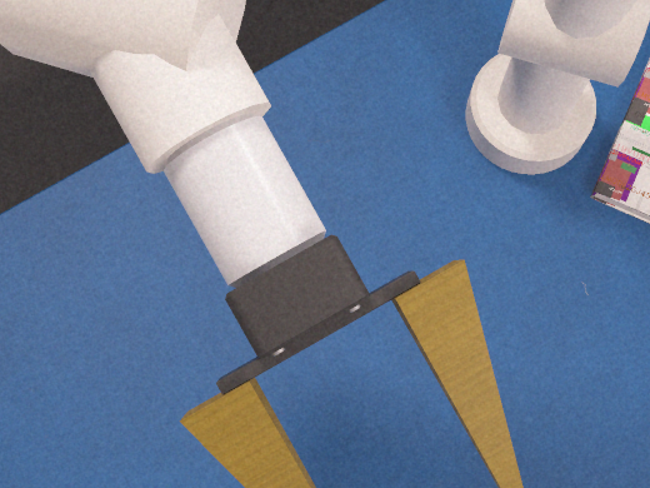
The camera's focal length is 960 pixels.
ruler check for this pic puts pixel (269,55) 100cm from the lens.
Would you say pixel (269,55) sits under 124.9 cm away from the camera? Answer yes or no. yes
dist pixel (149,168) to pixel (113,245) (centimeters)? 29.2
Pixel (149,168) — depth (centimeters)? 30
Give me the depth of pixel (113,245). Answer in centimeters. 58.1
